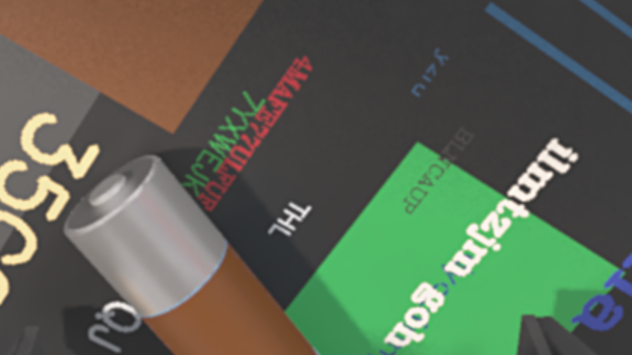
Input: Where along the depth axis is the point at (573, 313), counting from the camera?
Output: Maybe 0.166 m.
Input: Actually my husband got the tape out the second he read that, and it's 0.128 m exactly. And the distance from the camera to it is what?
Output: It's 0.128 m away.
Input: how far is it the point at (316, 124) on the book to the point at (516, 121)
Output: Straight line: 0.026 m.
